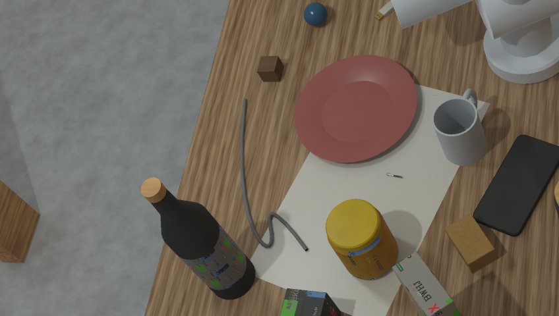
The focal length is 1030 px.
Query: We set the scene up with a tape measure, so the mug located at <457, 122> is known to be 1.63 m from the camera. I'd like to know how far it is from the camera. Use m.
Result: 1.63 m
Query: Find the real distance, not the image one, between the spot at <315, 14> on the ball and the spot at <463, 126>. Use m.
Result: 0.36 m
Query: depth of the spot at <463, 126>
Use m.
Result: 1.64 m
